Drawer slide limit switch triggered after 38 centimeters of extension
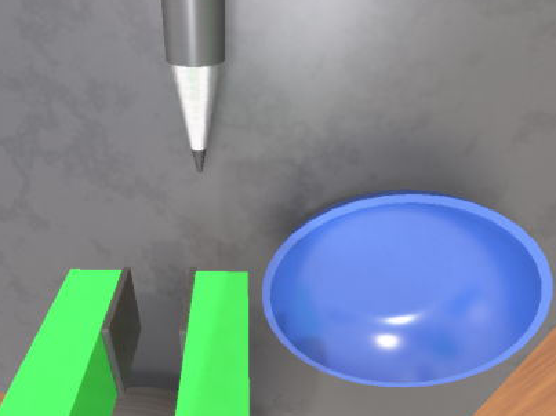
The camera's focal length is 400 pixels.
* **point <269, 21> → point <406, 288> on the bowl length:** 12 centimeters.
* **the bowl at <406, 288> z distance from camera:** 17 centimeters.
